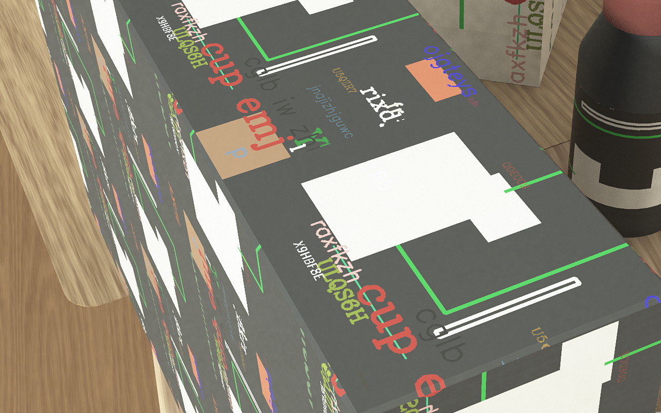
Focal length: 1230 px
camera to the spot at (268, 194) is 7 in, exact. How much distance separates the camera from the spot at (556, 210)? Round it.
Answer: 7 in
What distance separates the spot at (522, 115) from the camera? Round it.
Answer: 17 in
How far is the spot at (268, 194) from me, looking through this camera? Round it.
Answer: 7 in
